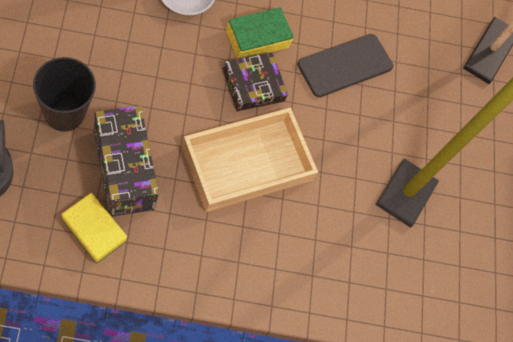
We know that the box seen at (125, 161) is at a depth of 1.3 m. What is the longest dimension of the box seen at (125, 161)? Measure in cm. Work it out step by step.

Distance ≈ 130.0 cm (as stated)
Edge pixels: (116, 109), (135, 212)
Apparent span = √((135 − 116)² + (212 − 109)²) = 105 px
Focal length ≈ 890 px
Real span = distance × apparent span / focal length = 130.0 × 105 / 890 = 15.3 cm
